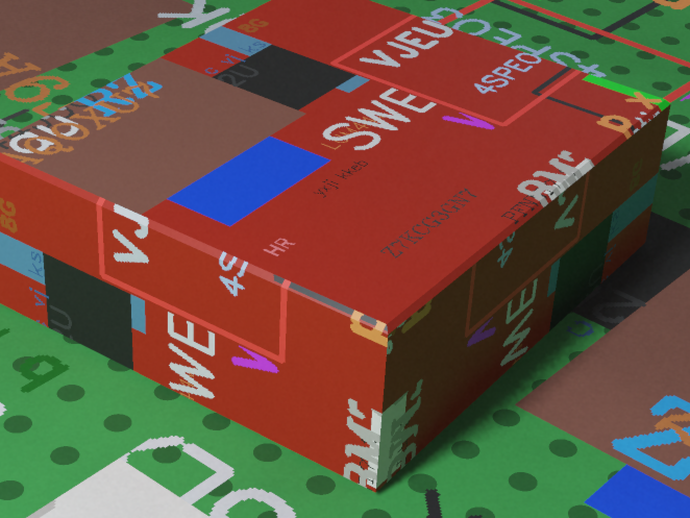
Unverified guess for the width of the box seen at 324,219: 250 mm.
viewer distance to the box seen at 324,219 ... 223 mm
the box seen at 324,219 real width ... 81 mm
